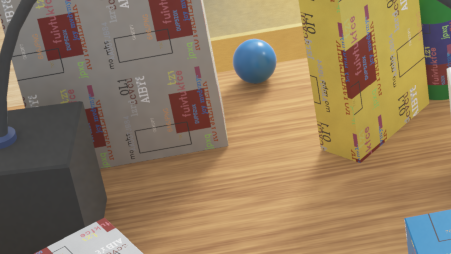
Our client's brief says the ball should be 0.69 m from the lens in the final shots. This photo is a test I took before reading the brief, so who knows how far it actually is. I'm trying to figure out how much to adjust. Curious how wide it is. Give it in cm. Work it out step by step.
Distance from the camera ≈ 118.0 cm
Edges: (232, 61), (276, 61)
Size in pixels = 276 - 232 = 44 px
Focal length ≈ 1340 px
Physical size = distance from the camera · size in pixels / focal length = 118.0 · 44 / 1340 = 3.9 cm
